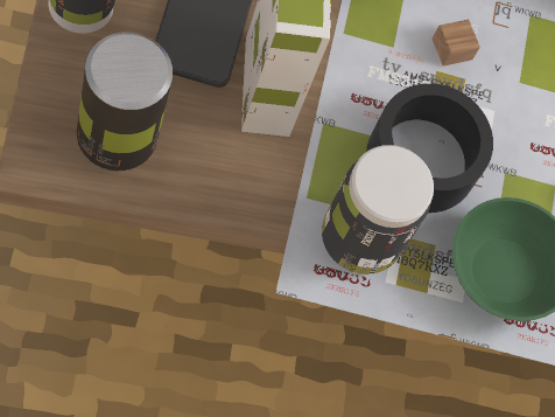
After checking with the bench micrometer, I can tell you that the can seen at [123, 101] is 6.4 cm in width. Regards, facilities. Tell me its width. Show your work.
Actual size = 6.4 cm (from the question)
So the width is 6.4 cm.
